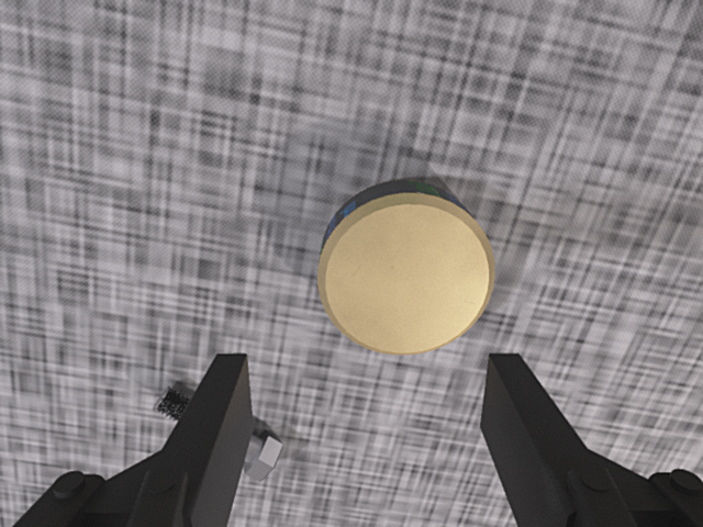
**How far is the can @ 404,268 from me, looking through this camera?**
roughly 22 centimetres

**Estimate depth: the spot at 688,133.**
roughly 24 centimetres

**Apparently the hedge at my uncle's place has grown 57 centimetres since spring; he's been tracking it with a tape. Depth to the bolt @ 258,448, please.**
roughly 29 centimetres

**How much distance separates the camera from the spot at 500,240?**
roughly 26 centimetres

